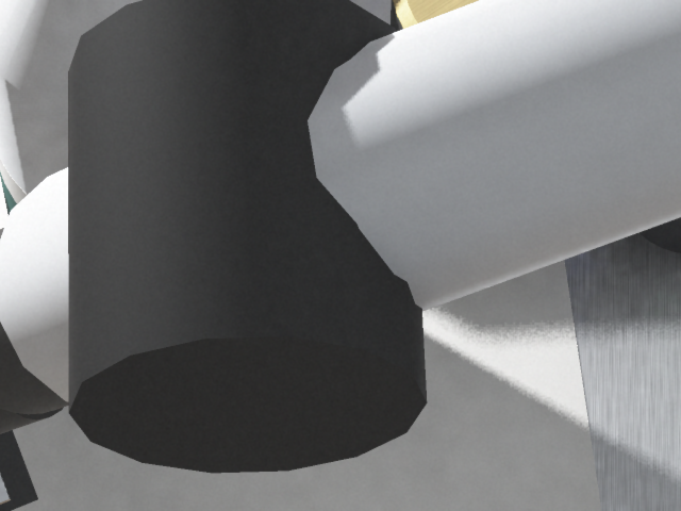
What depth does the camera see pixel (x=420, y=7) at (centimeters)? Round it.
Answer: ~114 cm.
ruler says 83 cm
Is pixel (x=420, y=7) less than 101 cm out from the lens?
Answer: Yes.
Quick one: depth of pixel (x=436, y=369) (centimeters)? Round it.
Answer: ~88 cm.
